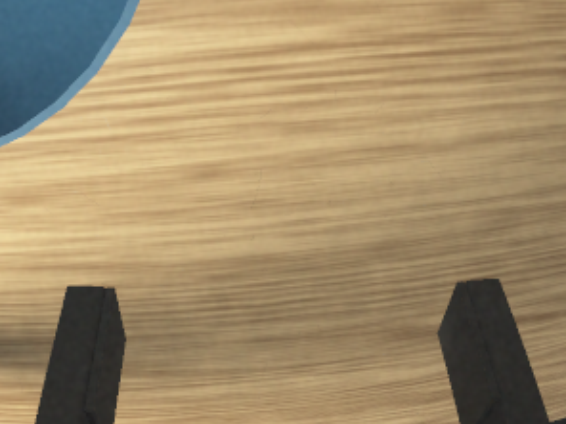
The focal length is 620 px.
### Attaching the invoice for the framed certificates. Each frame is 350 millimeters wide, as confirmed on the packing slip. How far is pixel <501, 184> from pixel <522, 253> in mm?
71

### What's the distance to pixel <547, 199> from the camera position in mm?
350

